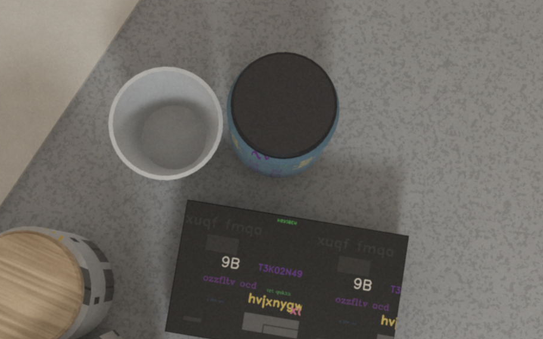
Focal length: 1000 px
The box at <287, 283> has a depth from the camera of 0.715m.
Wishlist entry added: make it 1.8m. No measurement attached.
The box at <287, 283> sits 0.715m from the camera.
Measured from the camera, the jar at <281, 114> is 0.656m away.
